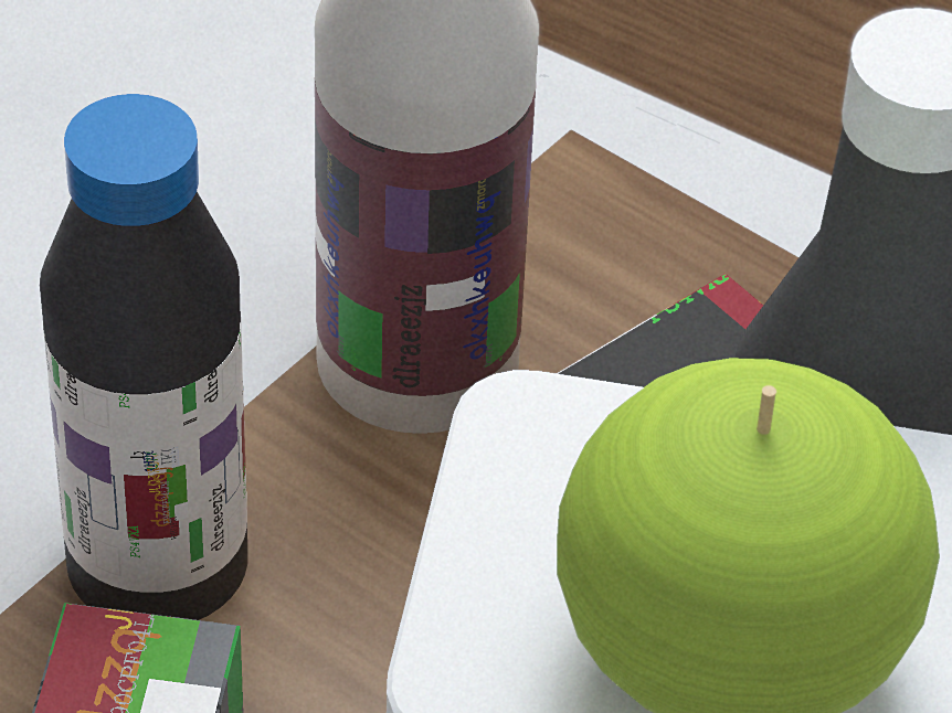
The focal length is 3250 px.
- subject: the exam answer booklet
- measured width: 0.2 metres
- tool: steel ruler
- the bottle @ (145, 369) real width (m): 0.05
